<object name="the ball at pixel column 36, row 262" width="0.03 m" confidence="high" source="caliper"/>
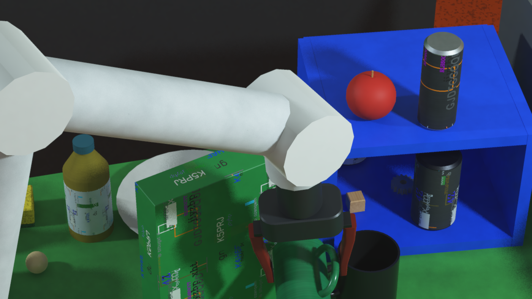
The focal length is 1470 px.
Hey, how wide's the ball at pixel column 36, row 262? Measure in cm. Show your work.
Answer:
Actual span = 3.0 cm (given)
No estimate is needed, so the answer is 3.0 cm.
